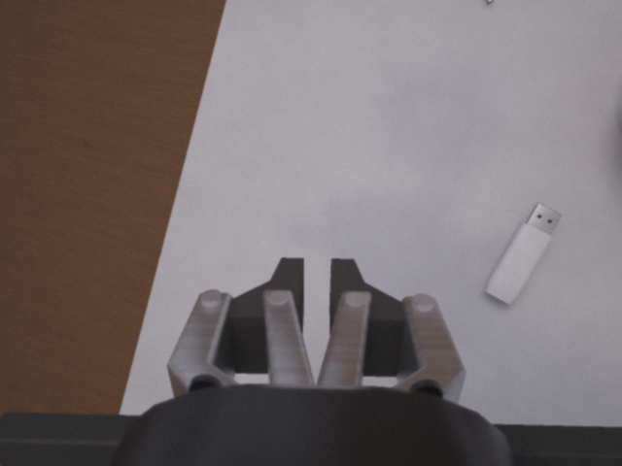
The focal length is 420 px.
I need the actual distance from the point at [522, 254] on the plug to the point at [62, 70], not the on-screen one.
around 148.2 centimetres
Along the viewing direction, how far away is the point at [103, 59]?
around 126.6 centimetres
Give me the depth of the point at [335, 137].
around 24.3 centimetres
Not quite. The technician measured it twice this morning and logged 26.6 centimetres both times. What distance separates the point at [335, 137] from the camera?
26.6 centimetres
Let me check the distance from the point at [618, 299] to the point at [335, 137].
around 18.2 centimetres
